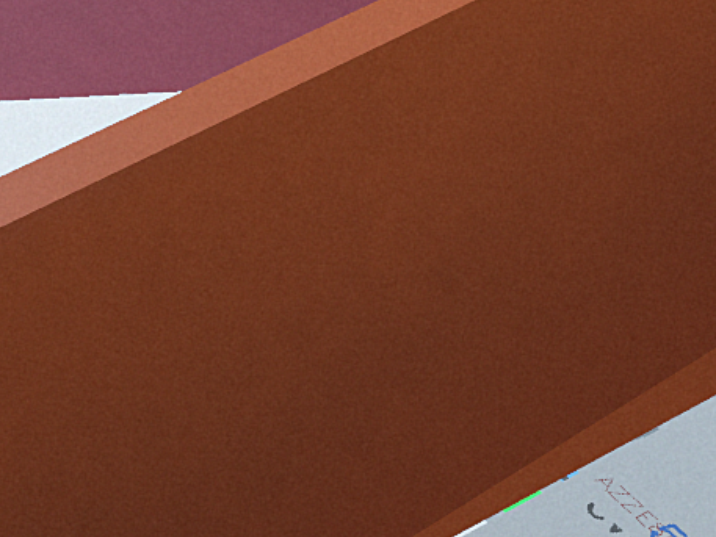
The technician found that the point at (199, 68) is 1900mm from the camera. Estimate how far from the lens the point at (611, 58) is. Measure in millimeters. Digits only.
589
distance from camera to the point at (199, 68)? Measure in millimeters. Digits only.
1900
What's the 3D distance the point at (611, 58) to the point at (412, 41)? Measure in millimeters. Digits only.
56
